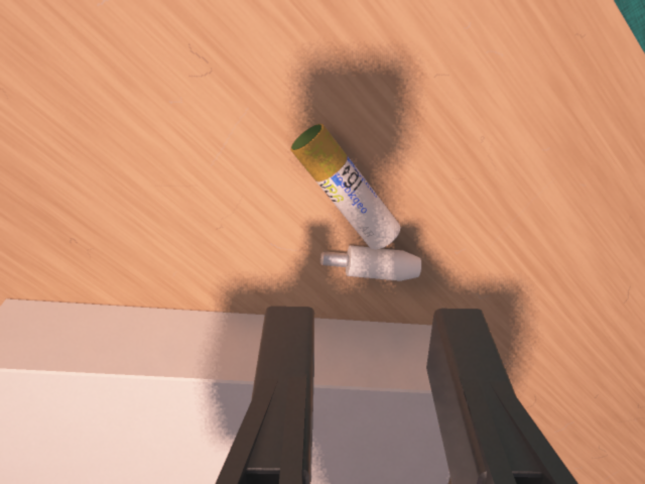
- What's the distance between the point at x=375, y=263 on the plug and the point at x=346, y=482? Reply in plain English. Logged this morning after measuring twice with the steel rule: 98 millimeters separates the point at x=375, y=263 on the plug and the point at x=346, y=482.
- It's 98 millimeters.
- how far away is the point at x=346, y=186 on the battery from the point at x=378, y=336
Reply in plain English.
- It comes to 74 millimeters.
